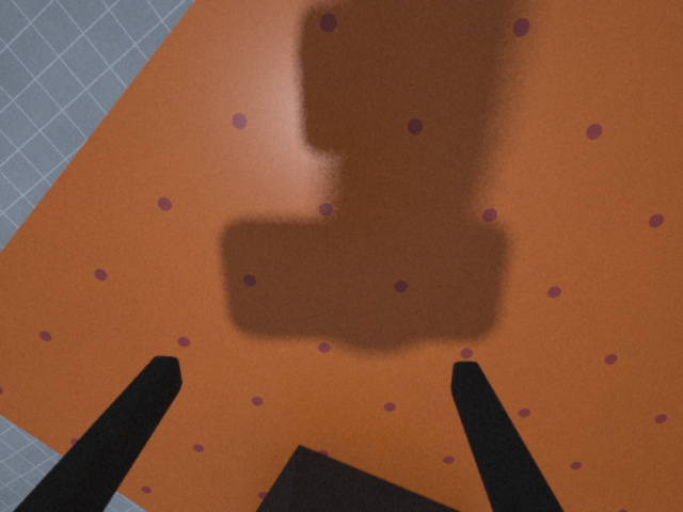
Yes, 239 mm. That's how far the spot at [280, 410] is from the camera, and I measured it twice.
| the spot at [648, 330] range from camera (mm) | 211 |
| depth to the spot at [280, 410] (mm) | 239 |
